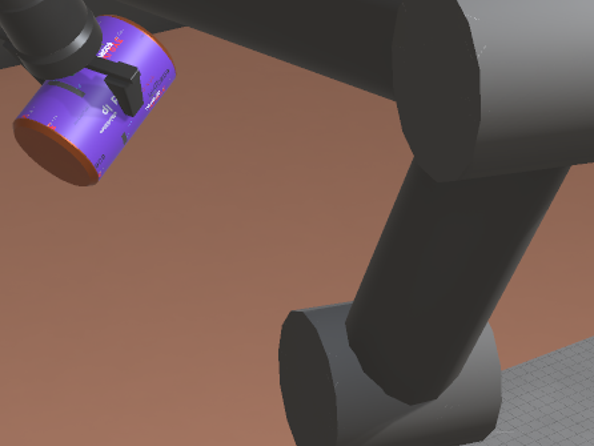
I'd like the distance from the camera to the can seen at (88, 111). About 119.9 cm.
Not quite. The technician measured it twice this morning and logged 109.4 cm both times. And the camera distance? 109.4 cm.
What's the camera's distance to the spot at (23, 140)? About 111.9 cm.
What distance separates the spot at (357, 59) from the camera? About 59.6 cm.
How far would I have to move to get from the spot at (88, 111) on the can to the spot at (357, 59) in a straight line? About 52.2 cm.
